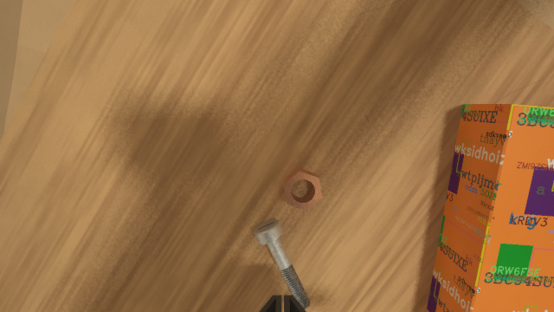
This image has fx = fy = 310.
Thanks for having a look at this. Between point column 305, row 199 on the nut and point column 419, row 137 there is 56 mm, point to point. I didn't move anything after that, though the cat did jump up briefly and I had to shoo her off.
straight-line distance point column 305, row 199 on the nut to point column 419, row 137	56 mm
